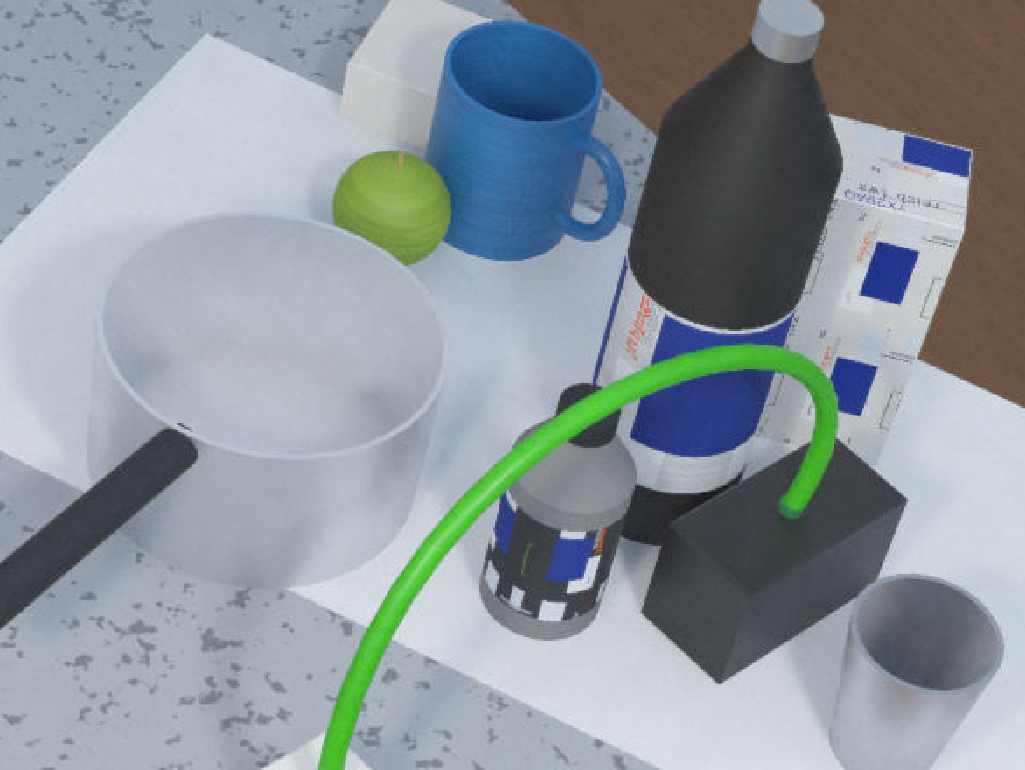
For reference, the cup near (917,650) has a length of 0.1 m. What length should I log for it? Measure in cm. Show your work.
Actual size ≈ 10.0 cm (from the question)
There's nothing to calculate: the length is 10.0 cm.
